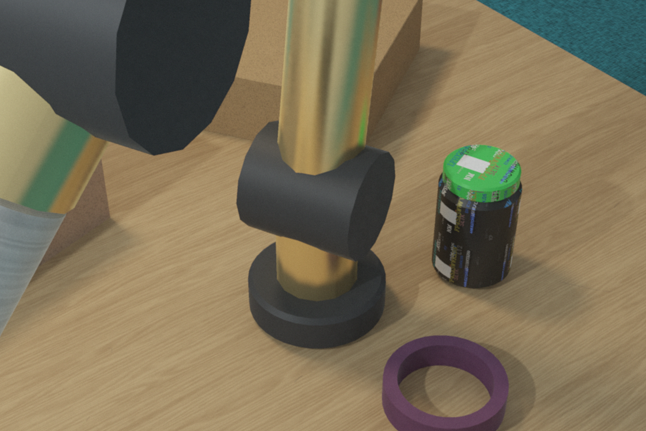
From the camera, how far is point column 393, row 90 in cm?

122.4cm

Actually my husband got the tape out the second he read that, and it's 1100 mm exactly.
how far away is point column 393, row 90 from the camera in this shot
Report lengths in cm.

110cm

